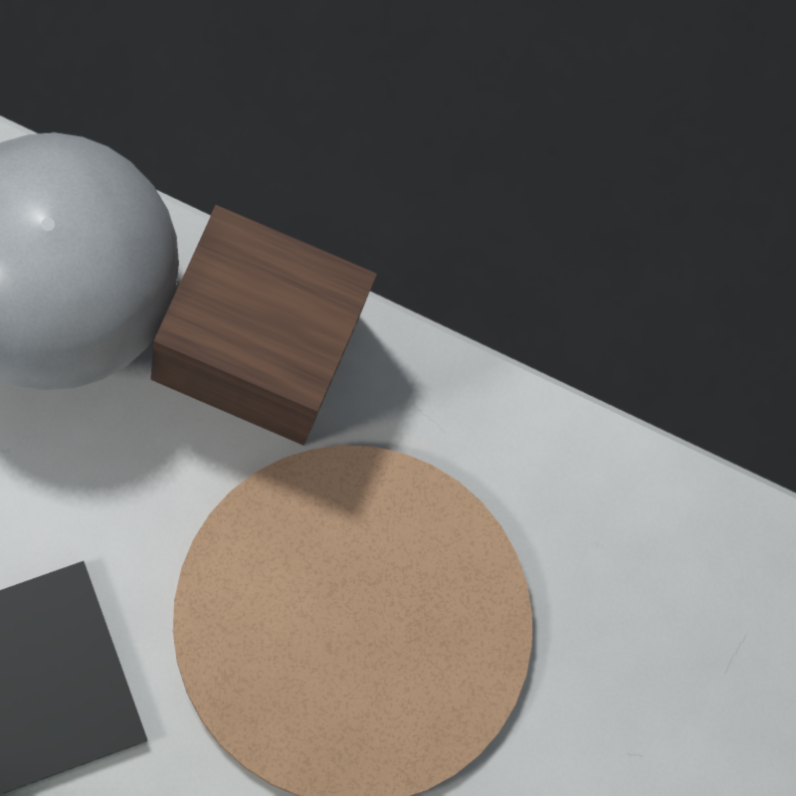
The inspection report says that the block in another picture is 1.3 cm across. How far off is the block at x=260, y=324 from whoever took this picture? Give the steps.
True span ≈ 4.6 cm
Edges: (177, 289), (340, 359)
Span in the image = √((340 − 177)² + (359 − 289)²) = 177 px
Focal length ≈ 2400 px
Depth = focal length × true span ÷ span in the image = 2400 × 4.6 ÷ 177 = 62.4 cm
